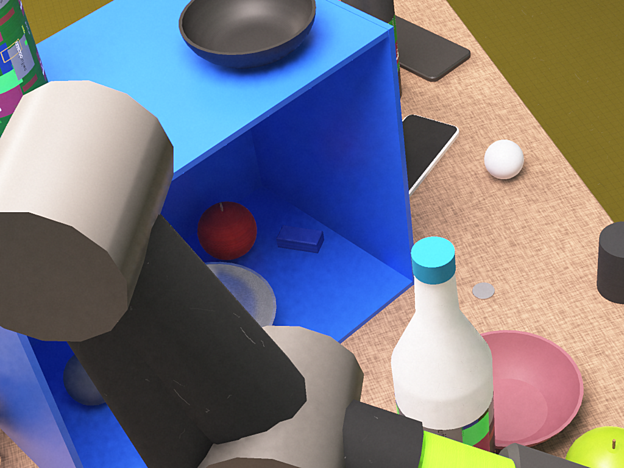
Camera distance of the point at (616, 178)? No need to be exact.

93 inches

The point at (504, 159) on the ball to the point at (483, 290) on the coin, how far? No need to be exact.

7 inches

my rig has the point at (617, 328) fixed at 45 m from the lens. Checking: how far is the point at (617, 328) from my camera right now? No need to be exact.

That 45 m doesn't fit this picture. I'd estimate 45 inches.

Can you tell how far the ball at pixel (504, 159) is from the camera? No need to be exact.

51 inches

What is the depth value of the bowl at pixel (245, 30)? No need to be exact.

41 inches

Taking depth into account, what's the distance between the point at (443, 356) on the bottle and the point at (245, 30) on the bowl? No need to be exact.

14 inches

